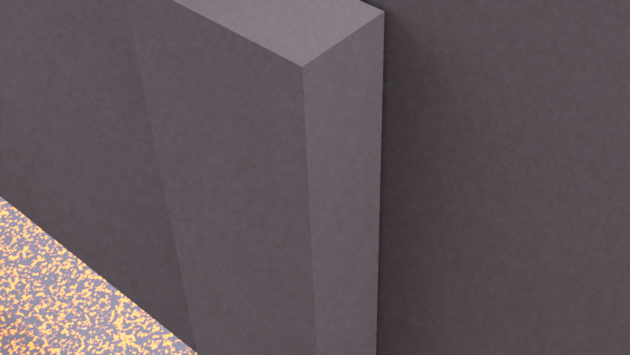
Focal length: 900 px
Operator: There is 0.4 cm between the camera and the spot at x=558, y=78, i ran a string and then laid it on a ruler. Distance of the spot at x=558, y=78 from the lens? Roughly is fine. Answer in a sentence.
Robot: 0.4 cm can't be right. It looks like about 16 cm.
